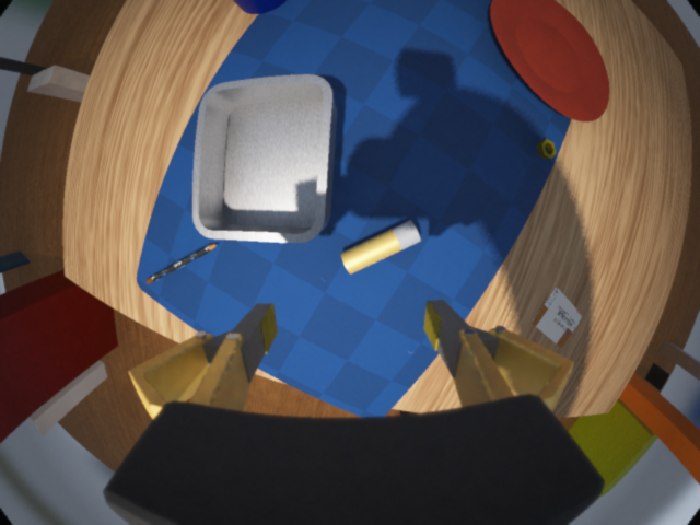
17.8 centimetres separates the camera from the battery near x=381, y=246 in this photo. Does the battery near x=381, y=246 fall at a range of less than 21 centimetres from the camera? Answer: Yes.
